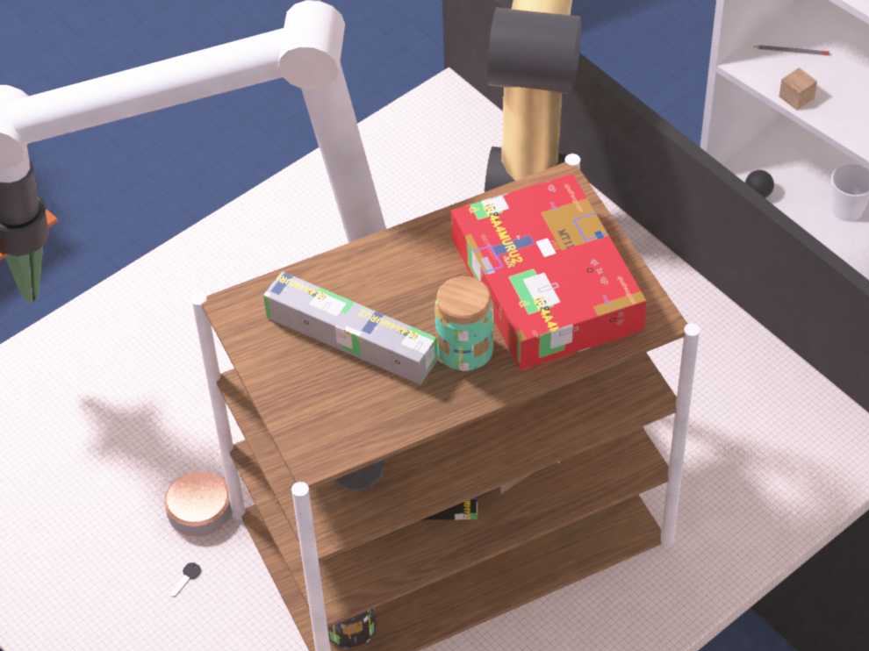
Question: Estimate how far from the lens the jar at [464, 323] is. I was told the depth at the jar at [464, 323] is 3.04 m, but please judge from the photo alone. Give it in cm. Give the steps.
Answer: Actual span ≈ 6.2 cm
Edges: (435, 323), (492, 323)
Span in the image = 492 − 435 = 57 px
Focal length ≈ 2070 px
Depth = focal length × actual span / span in the image = 2070 × 6.2 / 57 = 225.2 cm
